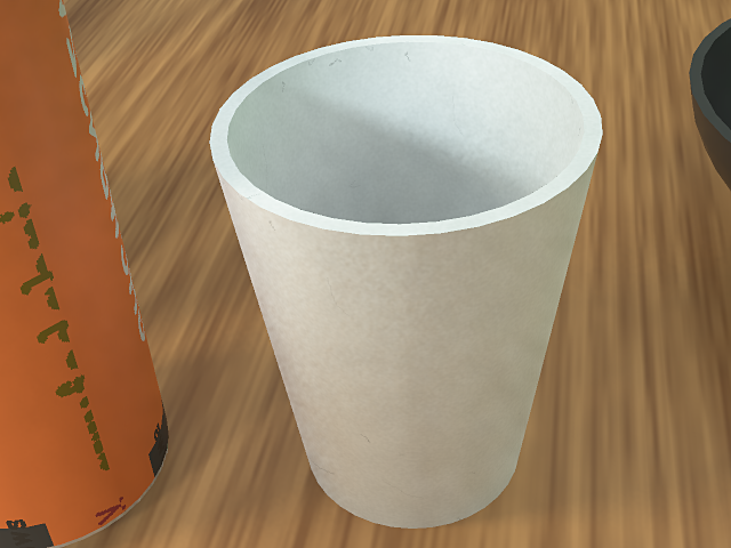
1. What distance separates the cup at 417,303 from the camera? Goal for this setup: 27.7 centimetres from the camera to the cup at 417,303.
About 16 centimetres.
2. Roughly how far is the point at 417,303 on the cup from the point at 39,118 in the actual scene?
About 6.6 centimetres.
